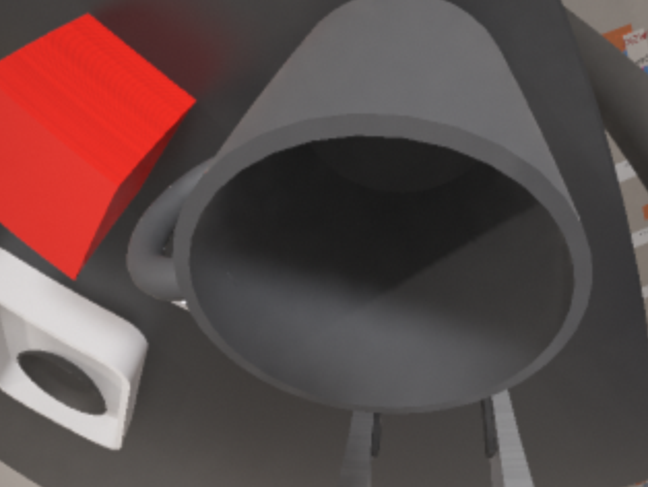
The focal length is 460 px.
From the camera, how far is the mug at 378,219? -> Roughly 146 millimeters
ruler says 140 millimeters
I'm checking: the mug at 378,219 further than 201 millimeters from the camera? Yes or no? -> No
